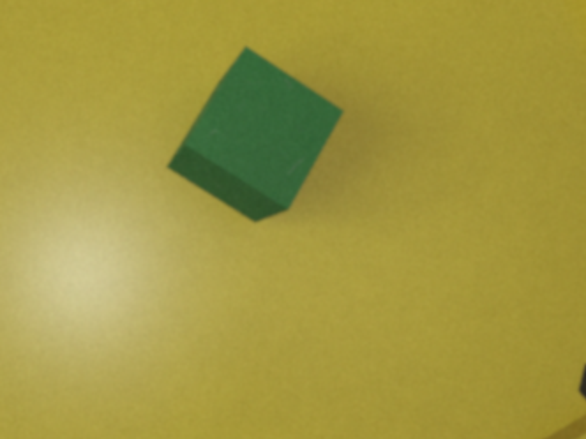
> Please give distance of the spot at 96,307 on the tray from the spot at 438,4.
My estimate is 12.7 centimetres.
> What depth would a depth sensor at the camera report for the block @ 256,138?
Looks like 15.6 centimetres.
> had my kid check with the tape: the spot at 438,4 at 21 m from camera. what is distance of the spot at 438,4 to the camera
That 21 m doesn't fit this picture. I'd estimate 20.7 centimetres.
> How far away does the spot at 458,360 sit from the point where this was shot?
Roughly 19.6 centimetres.
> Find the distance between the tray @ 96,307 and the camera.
I'd estimate 16.7 centimetres.
